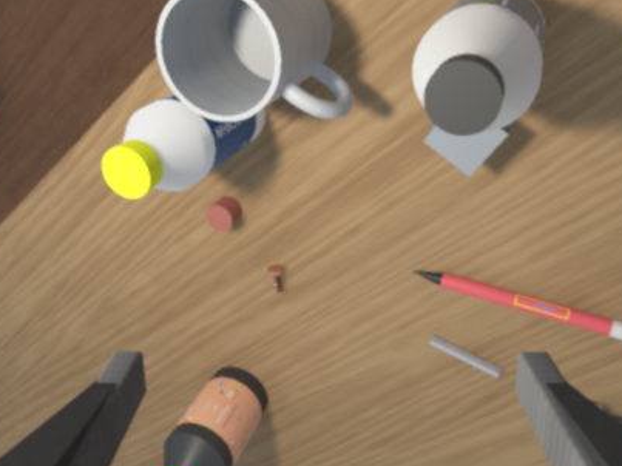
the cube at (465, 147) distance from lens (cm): 35.3
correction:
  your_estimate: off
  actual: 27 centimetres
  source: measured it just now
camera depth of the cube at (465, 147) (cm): 27
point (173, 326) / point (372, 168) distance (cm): 19.1
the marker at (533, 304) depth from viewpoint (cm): 31.6
